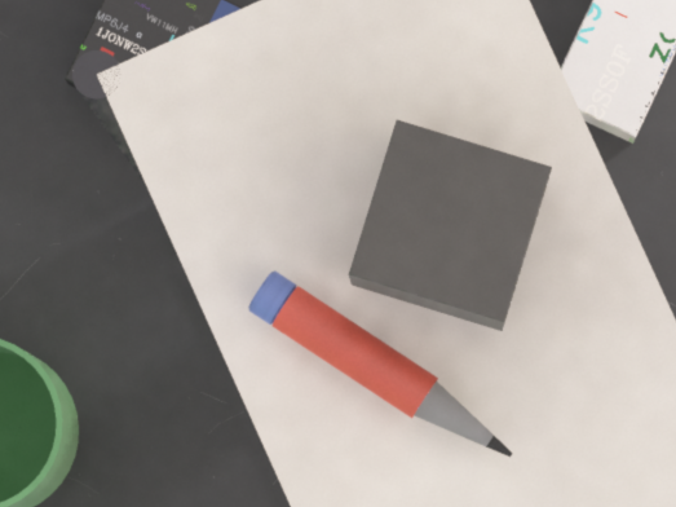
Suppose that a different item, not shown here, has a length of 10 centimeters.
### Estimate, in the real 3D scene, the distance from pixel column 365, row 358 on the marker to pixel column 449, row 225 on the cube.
7 centimeters

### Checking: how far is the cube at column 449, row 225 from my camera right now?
170 centimeters

